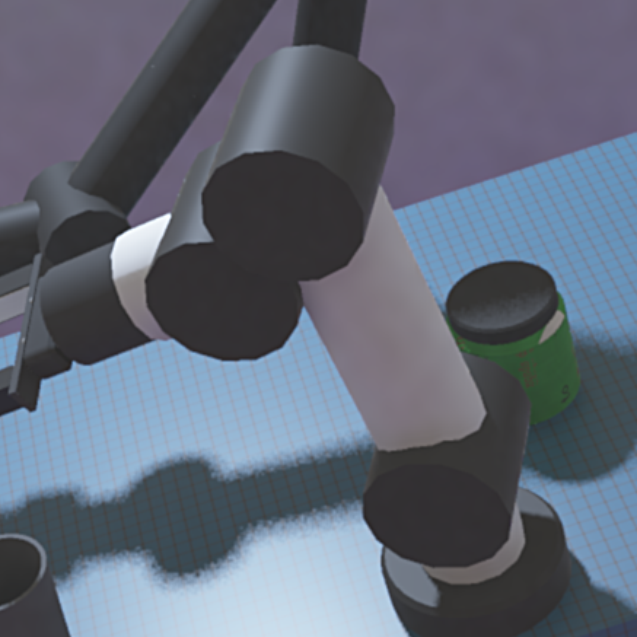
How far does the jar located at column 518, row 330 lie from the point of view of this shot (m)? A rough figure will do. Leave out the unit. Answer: 1.45
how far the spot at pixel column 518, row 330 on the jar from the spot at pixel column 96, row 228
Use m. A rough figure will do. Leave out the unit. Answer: 0.3
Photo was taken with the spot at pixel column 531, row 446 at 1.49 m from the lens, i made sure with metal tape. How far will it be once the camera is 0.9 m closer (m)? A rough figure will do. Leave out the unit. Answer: 0.59
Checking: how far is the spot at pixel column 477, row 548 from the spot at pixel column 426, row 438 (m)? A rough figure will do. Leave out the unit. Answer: 0.08
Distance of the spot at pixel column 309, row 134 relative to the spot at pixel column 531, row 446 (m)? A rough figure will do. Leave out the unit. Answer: 0.42
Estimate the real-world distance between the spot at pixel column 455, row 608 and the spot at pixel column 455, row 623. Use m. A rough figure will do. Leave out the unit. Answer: 0.01
